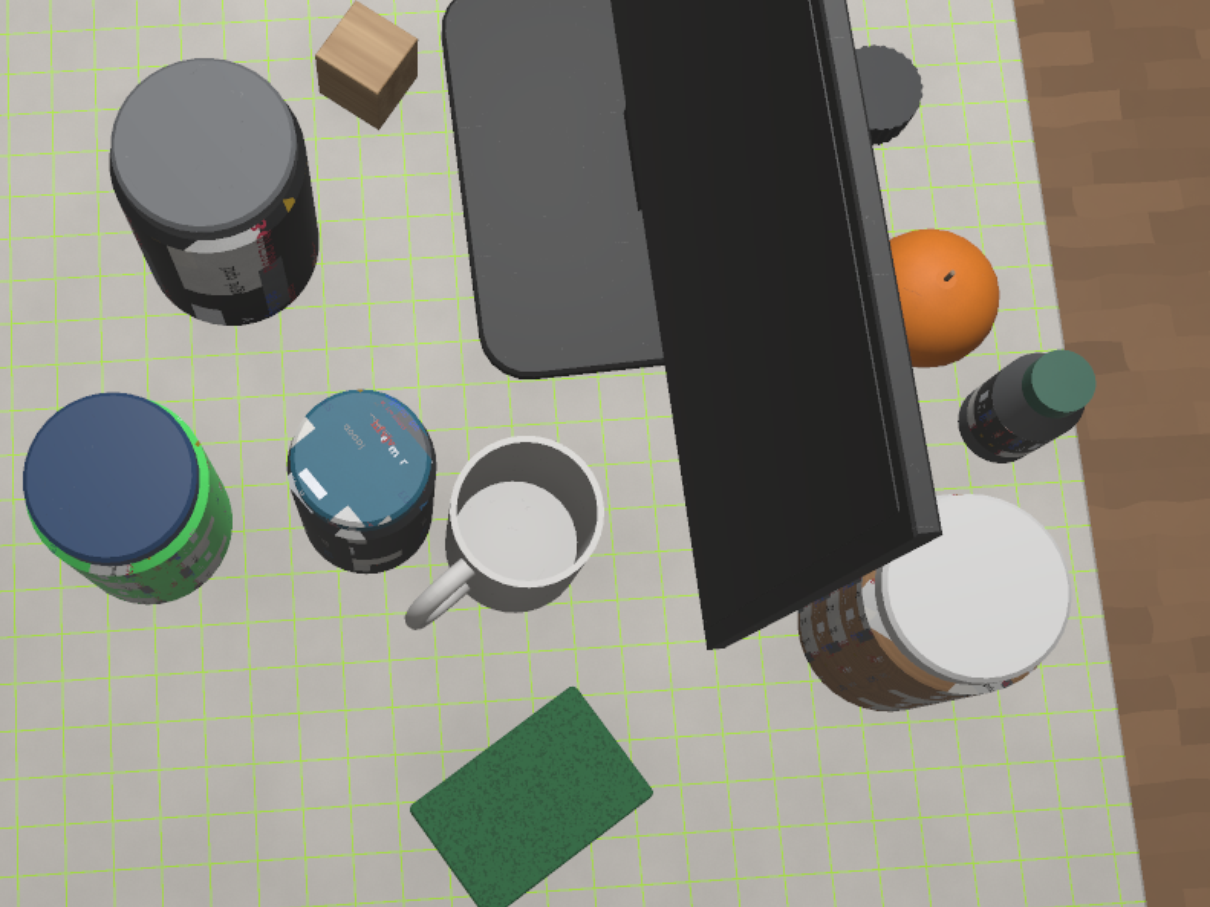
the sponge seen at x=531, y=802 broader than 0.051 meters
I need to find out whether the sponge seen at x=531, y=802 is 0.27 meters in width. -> Yes
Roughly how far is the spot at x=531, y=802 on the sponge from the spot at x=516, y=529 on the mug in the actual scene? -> 0.139 meters
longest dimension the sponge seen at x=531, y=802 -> 0.097 meters
